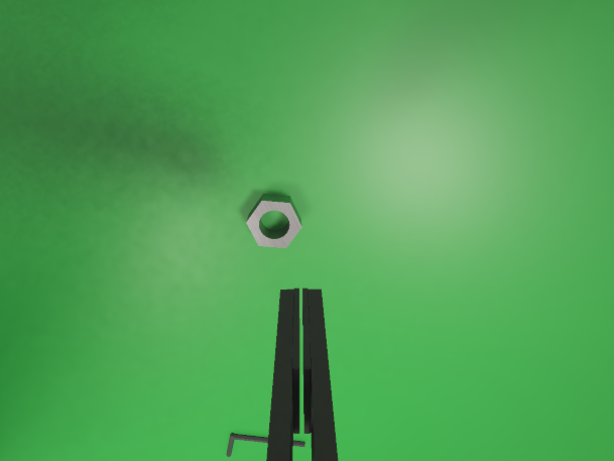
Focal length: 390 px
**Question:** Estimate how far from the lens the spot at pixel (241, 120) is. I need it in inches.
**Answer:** 7.8

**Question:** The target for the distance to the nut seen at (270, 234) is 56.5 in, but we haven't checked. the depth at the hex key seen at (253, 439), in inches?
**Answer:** 10.8

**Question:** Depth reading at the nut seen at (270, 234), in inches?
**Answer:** 8.4

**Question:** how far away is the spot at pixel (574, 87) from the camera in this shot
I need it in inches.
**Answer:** 7.9

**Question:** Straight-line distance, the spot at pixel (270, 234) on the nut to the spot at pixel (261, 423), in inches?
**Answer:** 5.8

